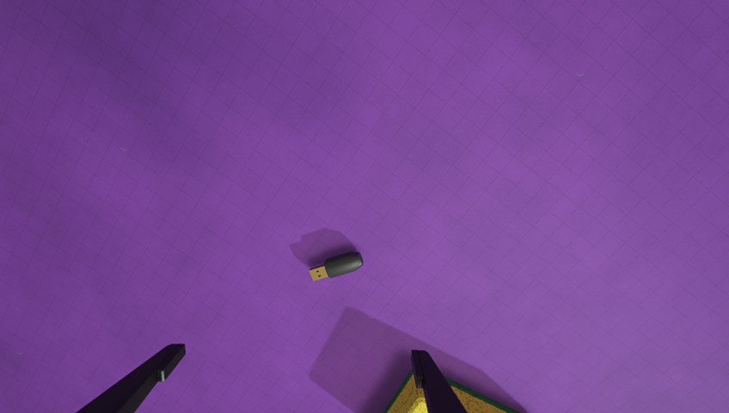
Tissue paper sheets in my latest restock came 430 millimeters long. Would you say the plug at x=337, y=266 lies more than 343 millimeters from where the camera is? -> nope
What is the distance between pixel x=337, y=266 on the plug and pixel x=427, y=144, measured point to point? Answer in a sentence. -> The straight-line distance between pixel x=337, y=266 on the plug and pixel x=427, y=144 is 98 millimeters.
